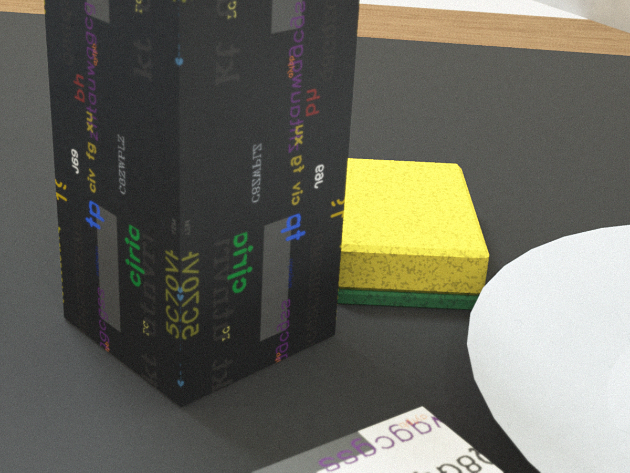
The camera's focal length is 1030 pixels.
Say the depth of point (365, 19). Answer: roughly 4416 millimetres
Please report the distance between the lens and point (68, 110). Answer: roughly 320 millimetres
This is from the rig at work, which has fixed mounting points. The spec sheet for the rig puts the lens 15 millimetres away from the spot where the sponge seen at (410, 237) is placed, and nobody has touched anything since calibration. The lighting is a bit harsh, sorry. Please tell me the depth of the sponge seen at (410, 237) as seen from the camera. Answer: I think there's been a mix-up: it looks like 381 millimetres, not 15 millimetres.
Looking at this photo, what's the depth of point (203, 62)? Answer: roughly 276 millimetres
